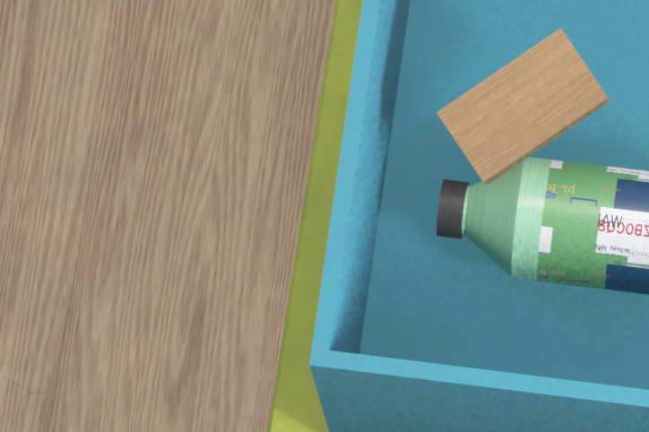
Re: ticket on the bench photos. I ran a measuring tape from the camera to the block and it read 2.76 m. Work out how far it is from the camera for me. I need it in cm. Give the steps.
Depth ≈ 276.0 cm (your figure)
Answer: 276.0 cm
